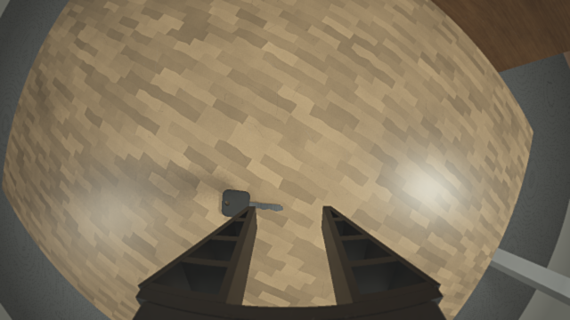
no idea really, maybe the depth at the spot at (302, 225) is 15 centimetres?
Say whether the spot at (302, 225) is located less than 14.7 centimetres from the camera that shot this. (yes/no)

No.

